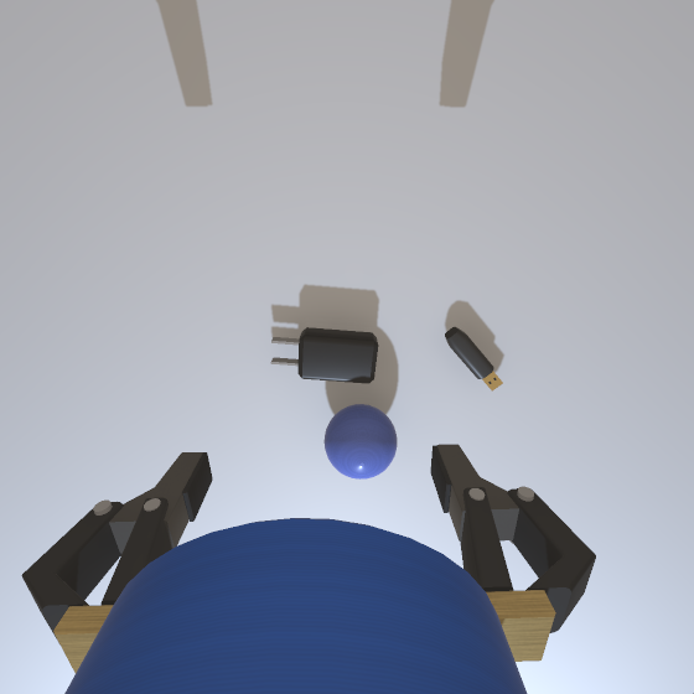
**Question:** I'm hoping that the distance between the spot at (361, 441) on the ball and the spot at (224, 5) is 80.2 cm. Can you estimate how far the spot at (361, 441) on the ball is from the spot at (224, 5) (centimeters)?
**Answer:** 21.2 cm

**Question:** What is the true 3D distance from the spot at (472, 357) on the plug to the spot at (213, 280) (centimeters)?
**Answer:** 15.1 cm

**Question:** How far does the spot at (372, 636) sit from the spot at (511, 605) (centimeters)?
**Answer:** 5.1 cm

